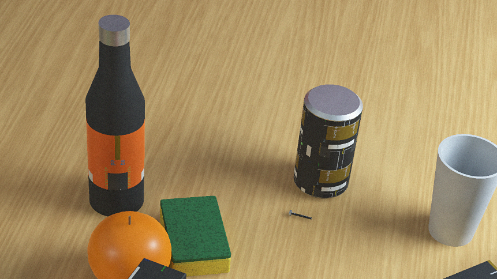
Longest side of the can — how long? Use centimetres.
13.3
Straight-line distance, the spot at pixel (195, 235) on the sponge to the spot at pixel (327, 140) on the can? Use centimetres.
18.1
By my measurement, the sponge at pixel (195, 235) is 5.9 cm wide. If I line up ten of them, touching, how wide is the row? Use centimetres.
59
